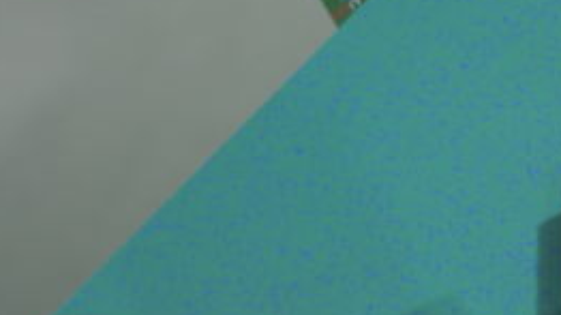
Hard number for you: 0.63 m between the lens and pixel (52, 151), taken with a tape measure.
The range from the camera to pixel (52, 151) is 0.63 m.
